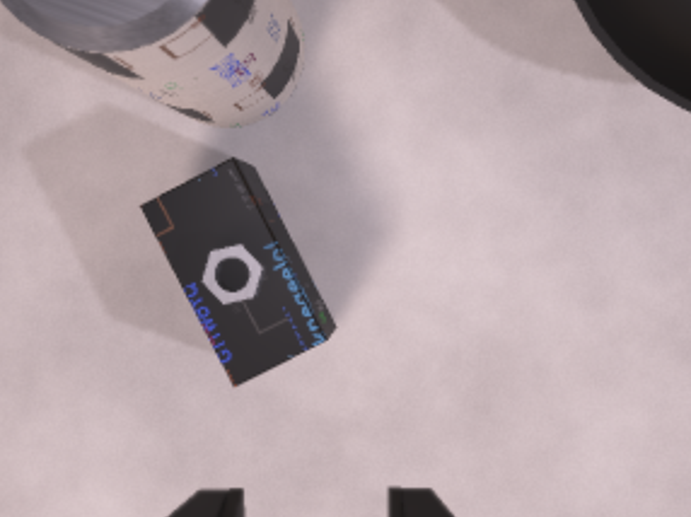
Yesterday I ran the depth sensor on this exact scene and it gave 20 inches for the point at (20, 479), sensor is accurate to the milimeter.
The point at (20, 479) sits 20 inches from the camera.
